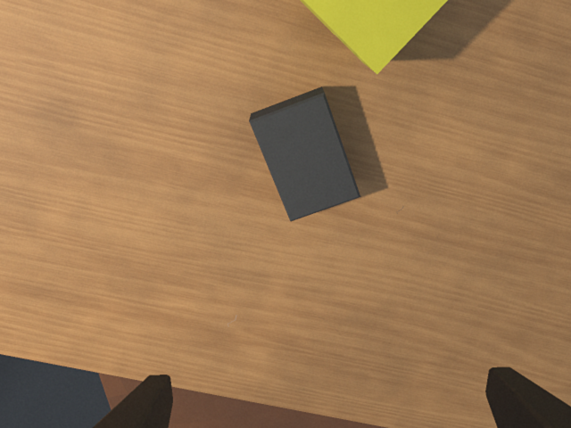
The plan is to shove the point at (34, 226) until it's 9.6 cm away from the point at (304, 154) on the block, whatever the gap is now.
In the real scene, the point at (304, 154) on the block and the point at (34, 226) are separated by 17.6 cm, point to point.
